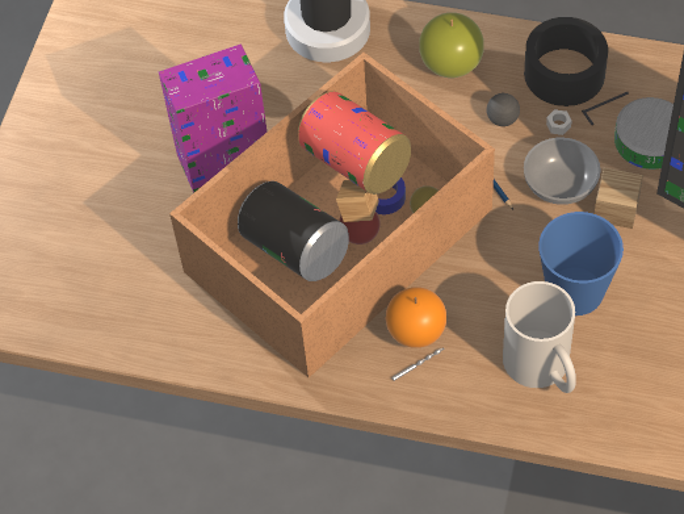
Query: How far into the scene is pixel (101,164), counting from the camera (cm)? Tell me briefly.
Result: The range from the camera to pixel (101,164) is 204 centimetres.
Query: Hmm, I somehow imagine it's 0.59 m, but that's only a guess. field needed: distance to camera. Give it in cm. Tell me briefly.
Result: Pixel (101,164) has a depth from the camera of 204 centimetres.
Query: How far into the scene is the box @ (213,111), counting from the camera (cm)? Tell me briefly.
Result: Seen from the camera, the box @ (213,111) lies at a depth of 190 centimetres.
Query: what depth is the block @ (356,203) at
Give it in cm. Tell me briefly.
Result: Relative to the camera, the block @ (356,203) sits at a depth of 189 centimetres.
